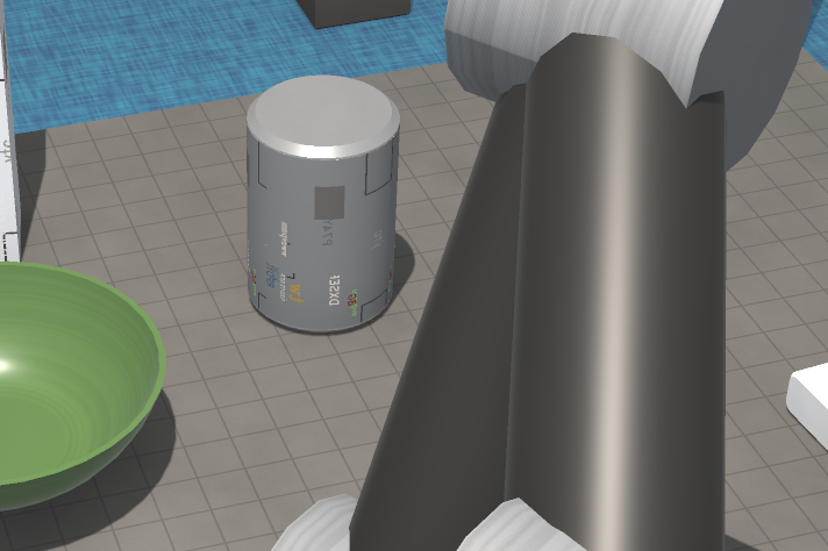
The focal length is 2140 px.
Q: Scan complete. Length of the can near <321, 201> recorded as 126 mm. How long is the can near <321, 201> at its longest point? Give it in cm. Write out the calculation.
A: Physical size = 12.6 cm (given)
Answer: 12.6 cm
